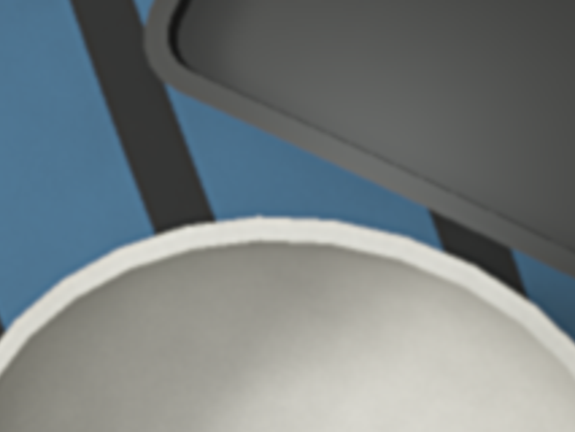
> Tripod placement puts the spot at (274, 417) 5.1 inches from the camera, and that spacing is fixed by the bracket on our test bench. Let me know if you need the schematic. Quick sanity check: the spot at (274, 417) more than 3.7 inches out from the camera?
Yes.
